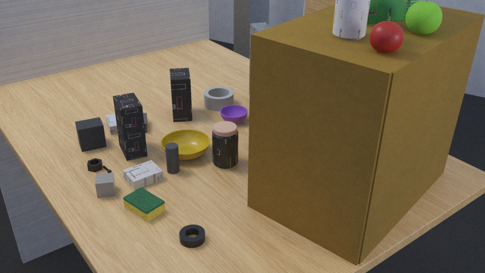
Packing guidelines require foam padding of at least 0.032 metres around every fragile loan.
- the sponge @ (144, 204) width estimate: 0.066 metres
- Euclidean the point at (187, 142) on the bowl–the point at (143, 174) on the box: 0.229 metres
